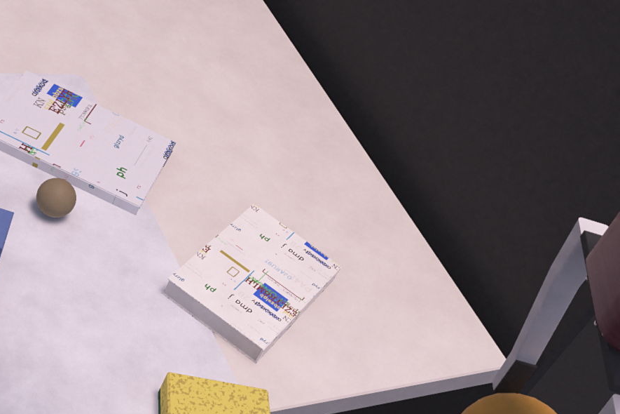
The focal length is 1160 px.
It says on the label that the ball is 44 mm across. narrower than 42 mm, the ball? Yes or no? no
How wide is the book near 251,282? 139 mm
